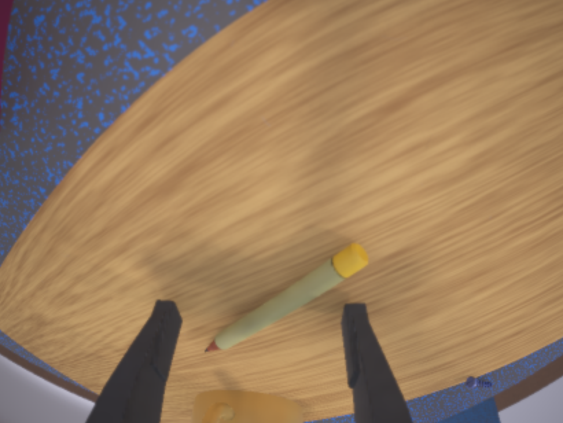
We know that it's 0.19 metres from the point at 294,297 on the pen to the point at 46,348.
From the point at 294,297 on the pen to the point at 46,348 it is 0.19 metres.
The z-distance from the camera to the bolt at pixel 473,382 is 0.14 metres.
